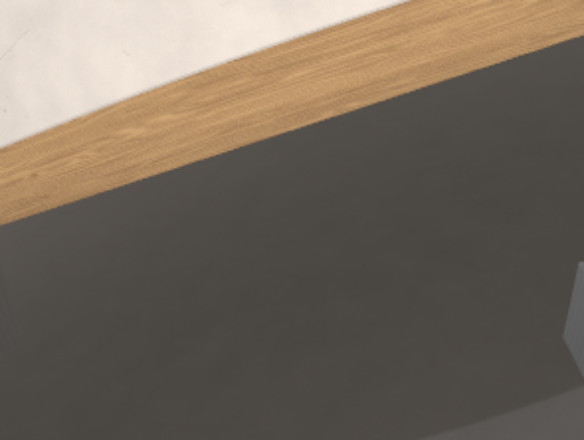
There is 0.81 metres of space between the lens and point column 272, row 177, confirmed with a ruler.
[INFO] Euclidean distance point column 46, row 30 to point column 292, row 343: 0.321 metres.
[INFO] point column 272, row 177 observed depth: 0.81 metres.
